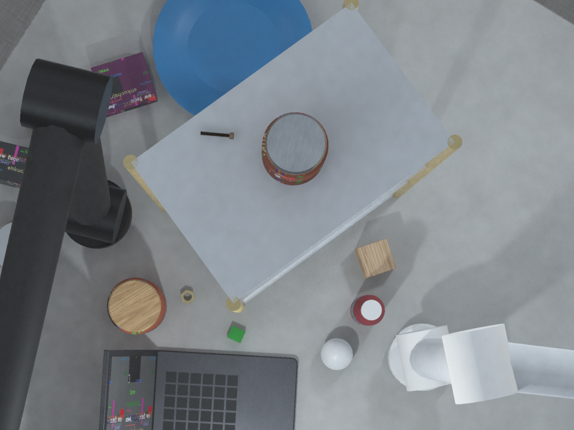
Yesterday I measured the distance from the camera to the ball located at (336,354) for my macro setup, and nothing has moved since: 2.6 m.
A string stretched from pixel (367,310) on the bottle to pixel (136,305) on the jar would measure 0.37 m.
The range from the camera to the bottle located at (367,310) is 2.51 m.
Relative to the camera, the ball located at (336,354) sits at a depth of 2.6 m.
